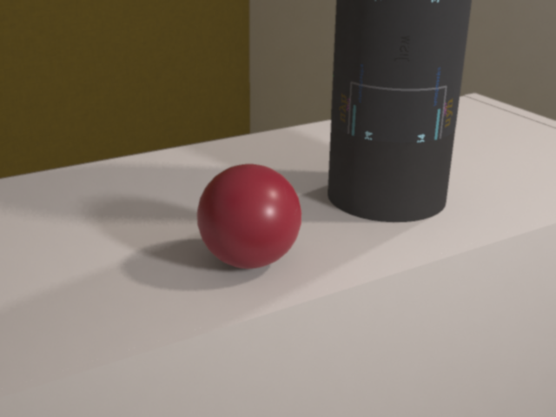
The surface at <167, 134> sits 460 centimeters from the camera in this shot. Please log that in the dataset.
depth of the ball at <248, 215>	34.9 centimeters
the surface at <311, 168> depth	51 centimeters
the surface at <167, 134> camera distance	460 centimeters
